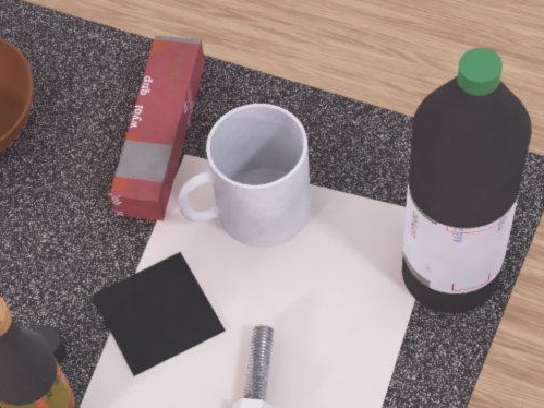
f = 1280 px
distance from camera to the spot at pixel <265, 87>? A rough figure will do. 131 cm
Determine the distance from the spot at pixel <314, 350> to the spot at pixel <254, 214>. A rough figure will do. 13 cm
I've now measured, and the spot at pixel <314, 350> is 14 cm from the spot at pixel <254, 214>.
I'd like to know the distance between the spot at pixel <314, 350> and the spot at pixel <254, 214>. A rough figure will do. 14 cm
